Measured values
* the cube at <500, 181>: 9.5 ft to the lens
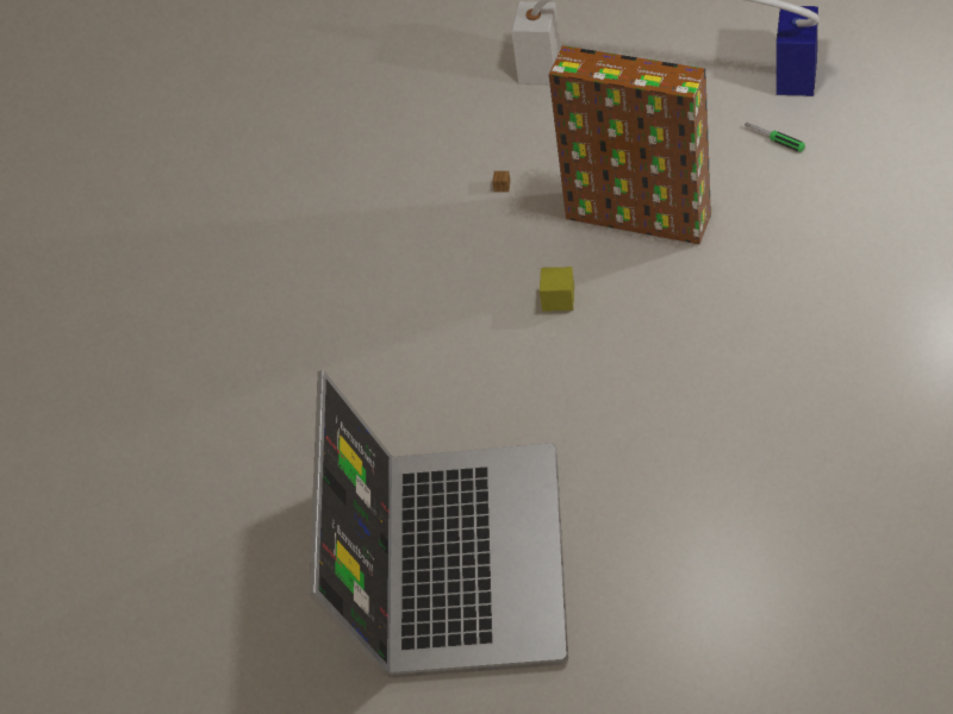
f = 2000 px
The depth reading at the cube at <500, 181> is 9.5 ft.
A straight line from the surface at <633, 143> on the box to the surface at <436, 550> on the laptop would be 2 ft long.
